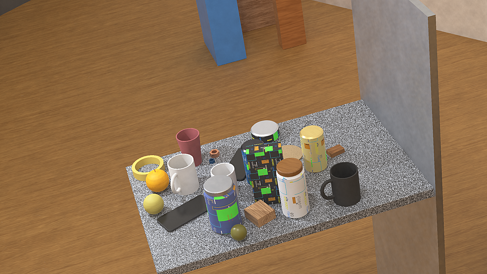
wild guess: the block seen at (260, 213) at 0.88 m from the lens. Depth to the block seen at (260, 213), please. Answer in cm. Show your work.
Physical size ≈ 6.6 cm
Edge pixels: (249, 219), (270, 207)
Size in the image = √((270 - 249)² + (219 - 207)²) = 24 px
Focal length ≈ 890 px
Depth = focal length · physical size / size in the image = 890 · 6.6 / 24 = 244.8 cm
